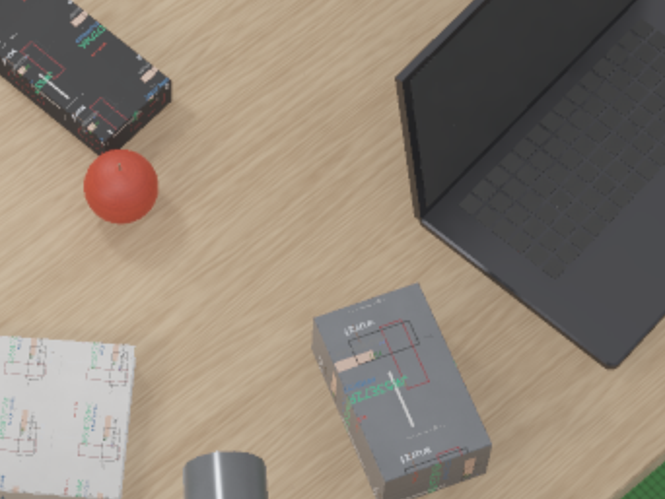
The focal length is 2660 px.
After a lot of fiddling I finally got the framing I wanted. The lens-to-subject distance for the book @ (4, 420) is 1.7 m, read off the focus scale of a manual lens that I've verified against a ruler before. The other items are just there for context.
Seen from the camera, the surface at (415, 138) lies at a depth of 1.72 m.
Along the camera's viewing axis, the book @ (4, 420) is 1.7 m out.
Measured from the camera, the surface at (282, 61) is 1.85 m away.
